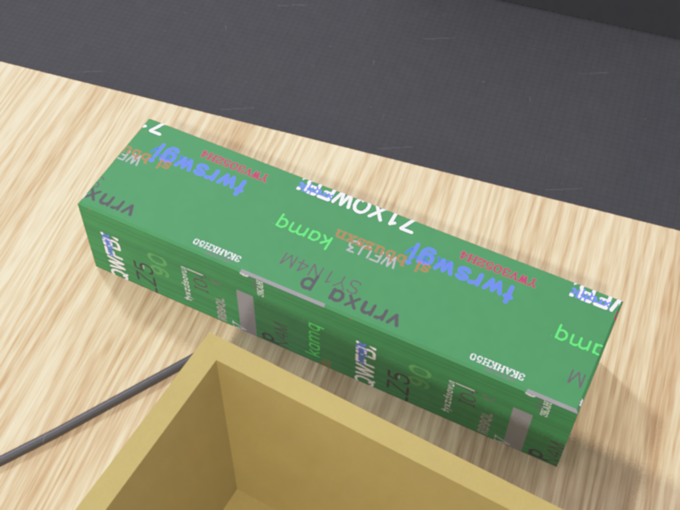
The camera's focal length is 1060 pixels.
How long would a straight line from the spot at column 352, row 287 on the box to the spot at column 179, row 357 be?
7 centimetres
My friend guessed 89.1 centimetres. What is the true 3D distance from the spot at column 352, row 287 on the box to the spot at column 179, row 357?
7 centimetres
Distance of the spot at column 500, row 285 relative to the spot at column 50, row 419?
15.5 centimetres
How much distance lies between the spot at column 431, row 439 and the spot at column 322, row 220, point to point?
8.1 centimetres
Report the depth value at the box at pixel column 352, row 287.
34.1 centimetres
